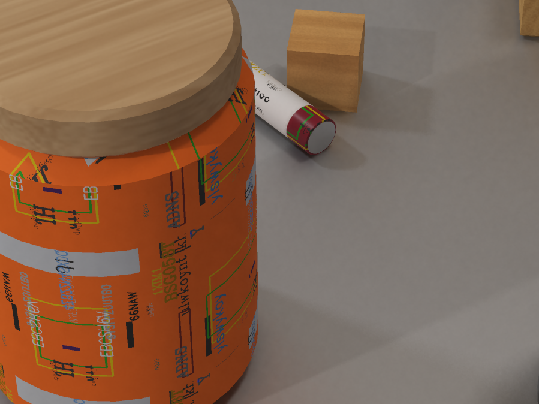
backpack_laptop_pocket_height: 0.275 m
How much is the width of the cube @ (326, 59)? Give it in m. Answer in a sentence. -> The cube @ (326, 59) has a width of 0.027 m.
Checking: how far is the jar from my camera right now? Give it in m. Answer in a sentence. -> In camera coordinates, the jar has a depth of 0.415 m.
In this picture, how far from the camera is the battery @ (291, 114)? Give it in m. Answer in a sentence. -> The camera is separated from the battery @ (291, 114) by 0.578 m.
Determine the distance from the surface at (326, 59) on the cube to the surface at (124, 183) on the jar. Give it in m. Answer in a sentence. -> The Euclidean distance from the surface at (326, 59) on the cube to the surface at (124, 183) on the jar measures 0.182 m.
